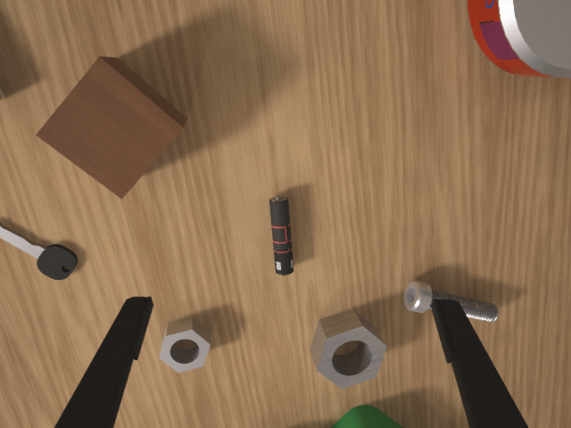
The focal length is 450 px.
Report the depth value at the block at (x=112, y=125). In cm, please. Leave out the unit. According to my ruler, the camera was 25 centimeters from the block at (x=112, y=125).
25

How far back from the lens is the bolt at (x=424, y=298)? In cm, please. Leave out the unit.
34.8

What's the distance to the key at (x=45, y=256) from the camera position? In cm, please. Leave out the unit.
31

